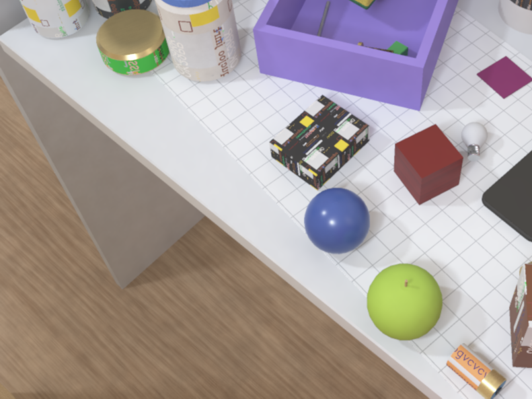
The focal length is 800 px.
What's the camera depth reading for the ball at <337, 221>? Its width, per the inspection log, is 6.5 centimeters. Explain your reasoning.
Physical size = 6.5 cm (your figure)
Edge pixels: (304, 221), (369, 221)
Size in the image = 369 - 304 = 65 px
Depth = focal length × physical size / size in the image = 800 × 6.5 / 65 = 80.0 cm
